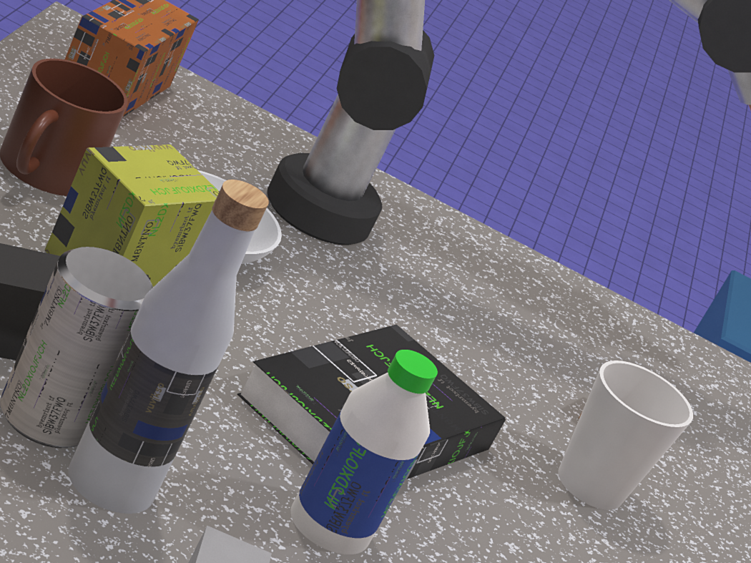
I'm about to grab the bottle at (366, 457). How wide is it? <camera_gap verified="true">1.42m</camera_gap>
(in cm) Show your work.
Distance = 142.0 cm (your figure)
Opposite edges: (331, 429), (409, 471)
Apparent size = √((409 - 331)² + (471 - 429)²) = 89 px
Focal length ≈ 1990 px
Real size = distance × apparent size / focal length = 142.0 × 89 / 1990 = 6.4 cm
